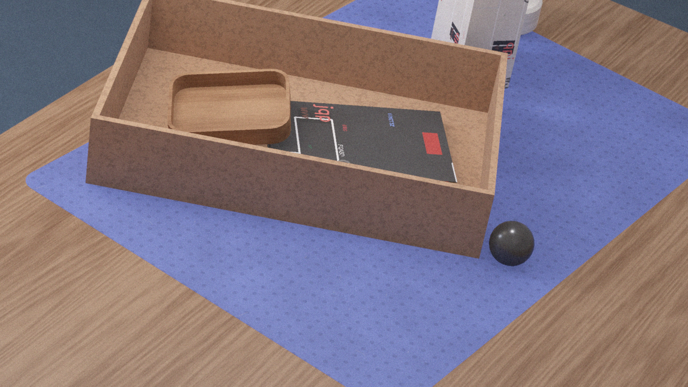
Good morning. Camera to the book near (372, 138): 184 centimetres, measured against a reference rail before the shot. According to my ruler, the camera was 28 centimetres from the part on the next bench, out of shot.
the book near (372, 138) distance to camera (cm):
184
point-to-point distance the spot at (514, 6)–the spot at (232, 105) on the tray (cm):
32
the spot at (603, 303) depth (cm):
170
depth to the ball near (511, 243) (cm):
170
